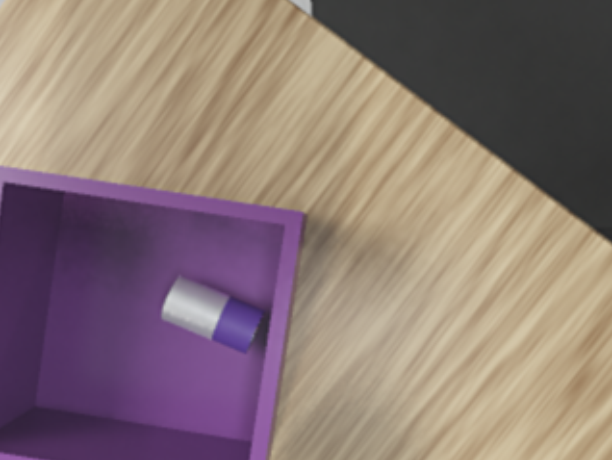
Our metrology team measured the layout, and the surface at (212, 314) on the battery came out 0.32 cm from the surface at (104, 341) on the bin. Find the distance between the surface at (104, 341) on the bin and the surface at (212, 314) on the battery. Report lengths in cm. It looks closer to 7.5 cm, so I'd double-check that 0.32 cm.
